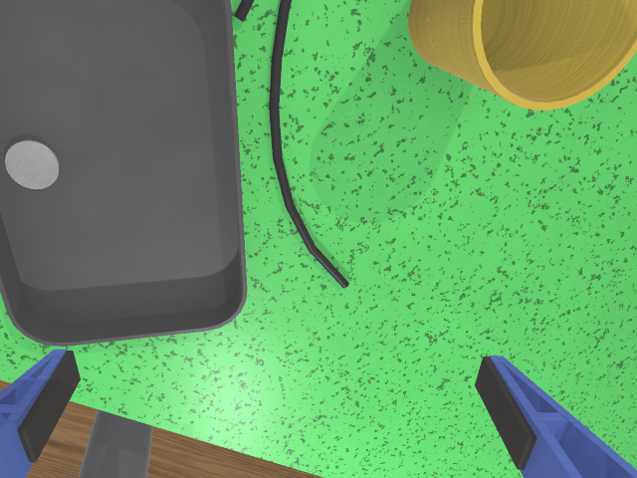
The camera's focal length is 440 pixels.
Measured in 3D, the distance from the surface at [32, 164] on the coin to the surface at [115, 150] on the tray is 41 mm.
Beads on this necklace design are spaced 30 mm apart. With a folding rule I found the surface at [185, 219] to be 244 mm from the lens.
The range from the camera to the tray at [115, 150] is 220 mm.
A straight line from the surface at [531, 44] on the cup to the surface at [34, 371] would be 240 mm long.
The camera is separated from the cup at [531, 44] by 221 mm.
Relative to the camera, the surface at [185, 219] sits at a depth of 244 mm.
